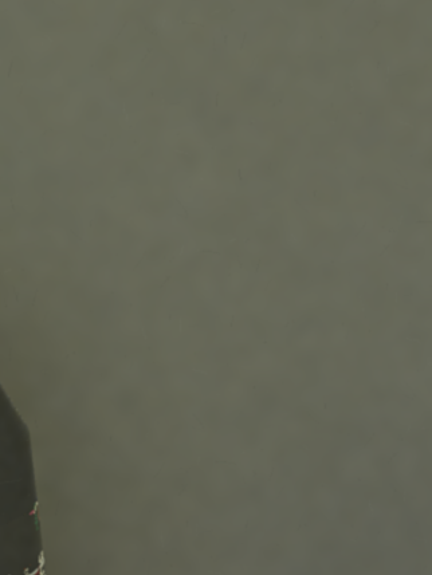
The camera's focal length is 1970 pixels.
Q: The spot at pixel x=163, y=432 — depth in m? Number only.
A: 1.123
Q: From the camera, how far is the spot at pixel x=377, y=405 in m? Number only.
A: 1.15
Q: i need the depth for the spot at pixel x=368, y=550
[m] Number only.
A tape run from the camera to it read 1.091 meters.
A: 1.091
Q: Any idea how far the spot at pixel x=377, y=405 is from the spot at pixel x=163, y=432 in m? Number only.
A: 0.119
